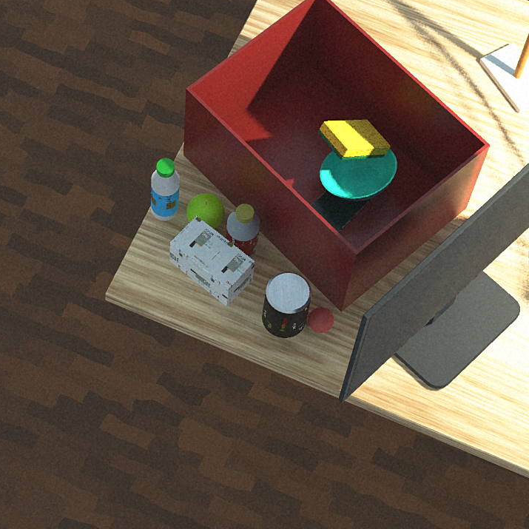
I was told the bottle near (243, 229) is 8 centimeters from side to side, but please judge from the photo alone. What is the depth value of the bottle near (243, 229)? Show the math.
True size ≈ 5.4 cm
Endpoints: (226, 228), (258, 232)
Apparent size = sqrt((258 - 226)^2 + (232 - 228)^2) = 32 px
Focal length ≈ 1630 px
Distance = focal length * true size / apparent size = 1630 * 5.4 / 32 = 275.1 cm
